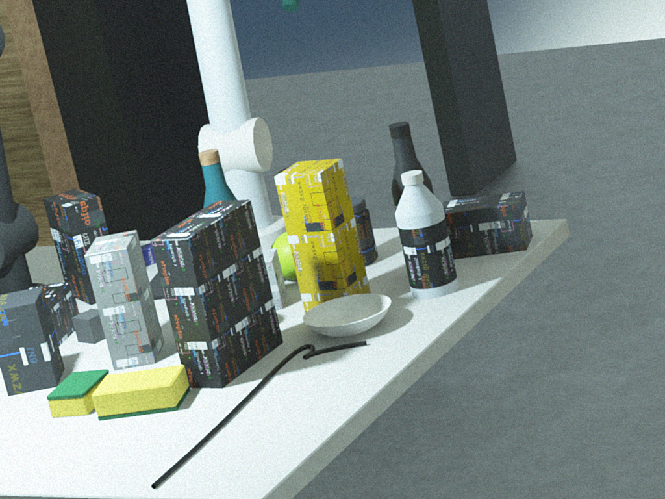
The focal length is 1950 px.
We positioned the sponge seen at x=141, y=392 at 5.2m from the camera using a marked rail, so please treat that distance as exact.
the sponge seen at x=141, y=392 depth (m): 5.2
